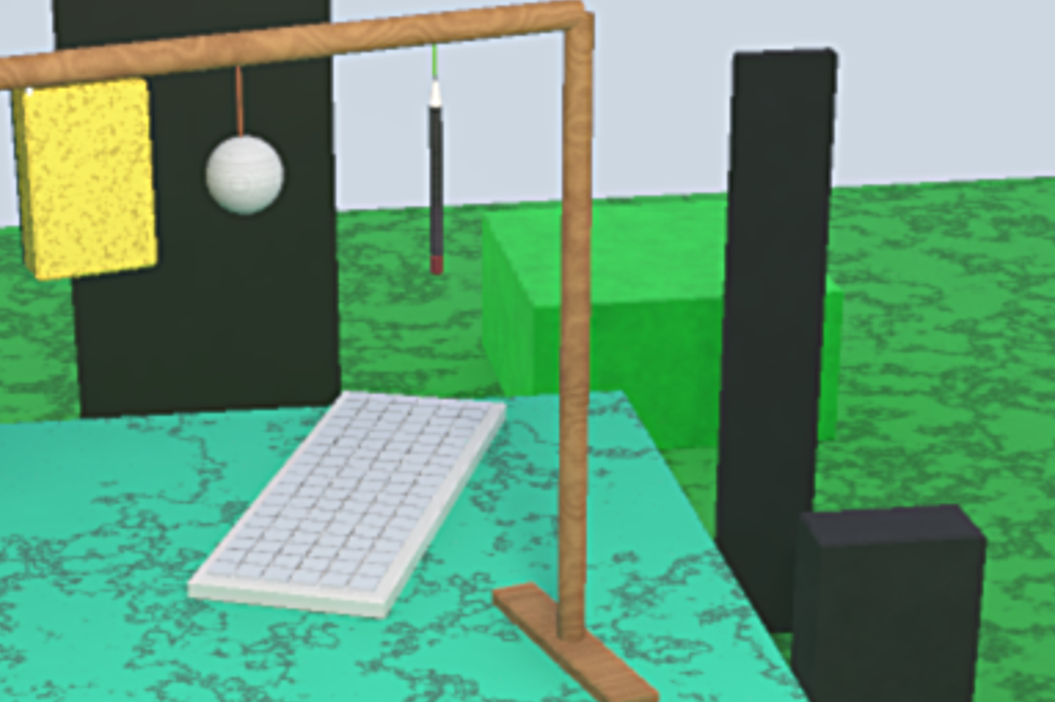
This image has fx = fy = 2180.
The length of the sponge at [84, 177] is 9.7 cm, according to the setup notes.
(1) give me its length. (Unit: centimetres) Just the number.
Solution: 9.7
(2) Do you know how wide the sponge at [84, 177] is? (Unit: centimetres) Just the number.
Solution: 6.7
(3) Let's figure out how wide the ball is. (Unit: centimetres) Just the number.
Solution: 3.8
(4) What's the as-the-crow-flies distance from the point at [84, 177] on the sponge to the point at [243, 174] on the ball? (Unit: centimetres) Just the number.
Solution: 8.1
